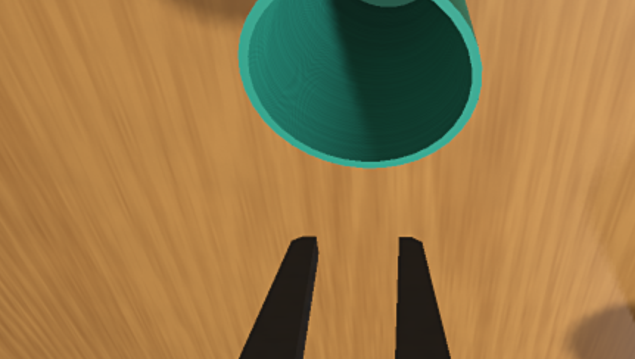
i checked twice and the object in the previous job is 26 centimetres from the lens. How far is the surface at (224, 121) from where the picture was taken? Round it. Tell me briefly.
Depth: 33 centimetres.
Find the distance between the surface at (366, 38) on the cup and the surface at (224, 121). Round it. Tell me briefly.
Looks like 11 centimetres.
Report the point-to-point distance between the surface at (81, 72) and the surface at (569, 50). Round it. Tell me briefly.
Roughly 24 centimetres in a straight line.
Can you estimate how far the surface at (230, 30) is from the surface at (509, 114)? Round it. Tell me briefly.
Around 14 centimetres, point to point.
